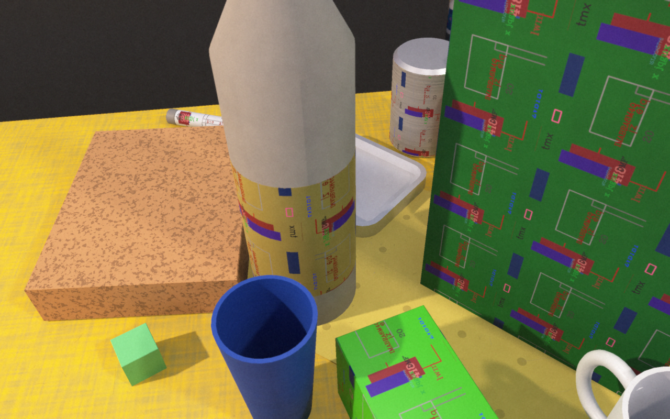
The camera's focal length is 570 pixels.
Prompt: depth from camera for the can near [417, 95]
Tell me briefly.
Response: The range from the camera to the can near [417, 95] is 574 mm.

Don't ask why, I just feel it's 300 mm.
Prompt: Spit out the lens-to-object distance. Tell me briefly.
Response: Relative to the camera, the can near [417, 95] sits at a depth of 574 mm.

